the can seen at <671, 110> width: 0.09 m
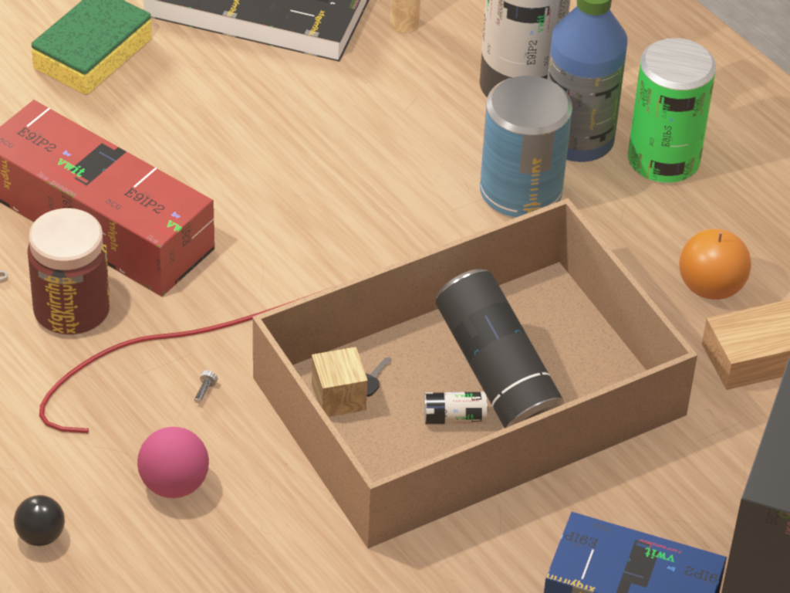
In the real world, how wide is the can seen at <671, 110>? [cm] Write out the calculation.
Physical size ≈ 9.0 cm (given)
There's nothing to calculate: the width is 9.0 cm.
